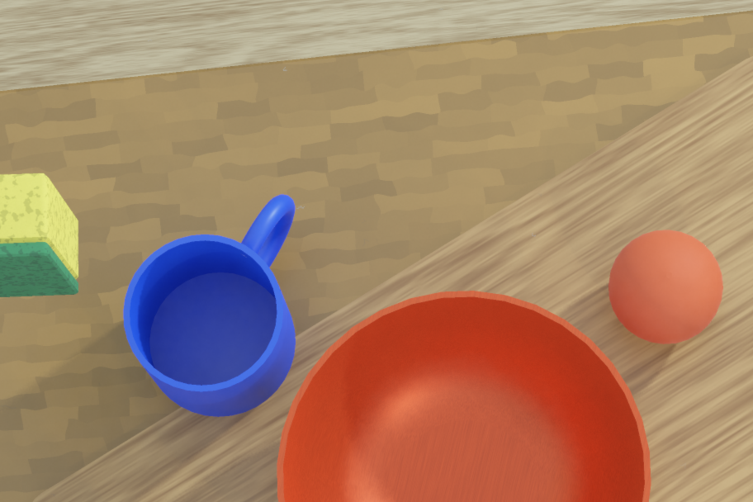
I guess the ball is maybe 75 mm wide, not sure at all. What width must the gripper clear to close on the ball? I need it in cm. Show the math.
Depth ~ 130.5 cm
Endpoints: (612, 265), (717, 307)
Size in the image = sqrt((717 - 612)**2 + (307 - 265)**2) = 113 px
Focal length ~ 2660 px
True size = depth * size in the image / focal length = 130.5 * 113 / 2660 = 5.5 cm
